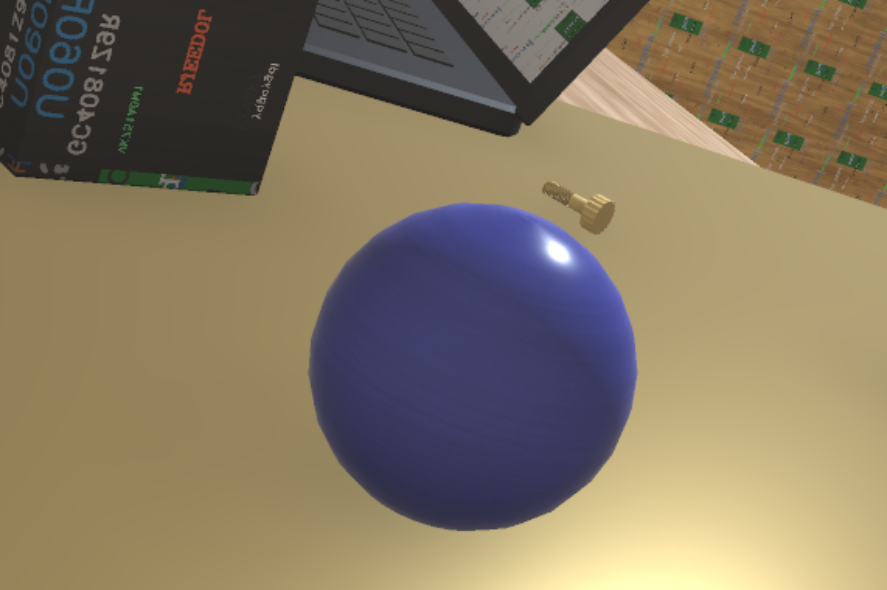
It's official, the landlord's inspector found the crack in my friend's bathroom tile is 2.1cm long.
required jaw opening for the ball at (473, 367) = 5.4cm
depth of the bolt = 46.9cm
